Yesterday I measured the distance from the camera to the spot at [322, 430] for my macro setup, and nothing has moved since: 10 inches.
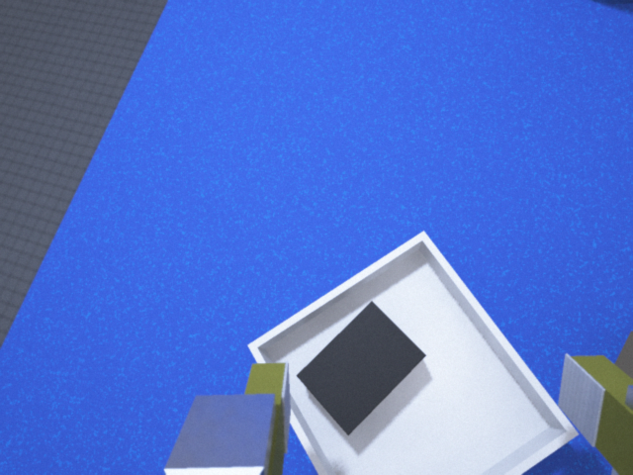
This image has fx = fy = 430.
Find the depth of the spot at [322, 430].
10 inches.

